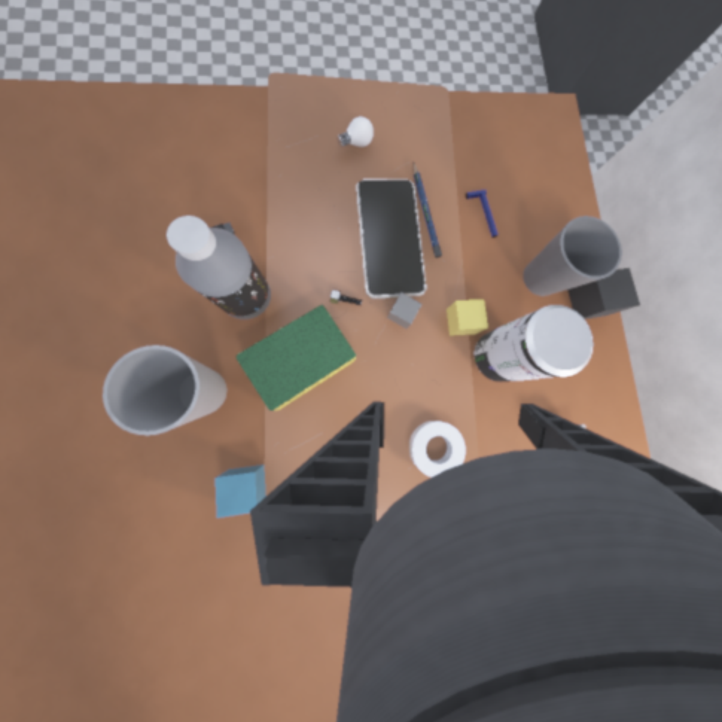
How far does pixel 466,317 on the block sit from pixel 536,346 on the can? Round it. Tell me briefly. My estimate is 10 centimeters.
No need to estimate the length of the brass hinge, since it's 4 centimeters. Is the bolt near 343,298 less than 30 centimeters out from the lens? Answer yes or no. No
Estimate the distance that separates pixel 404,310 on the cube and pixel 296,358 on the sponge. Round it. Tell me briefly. ~13 centimeters
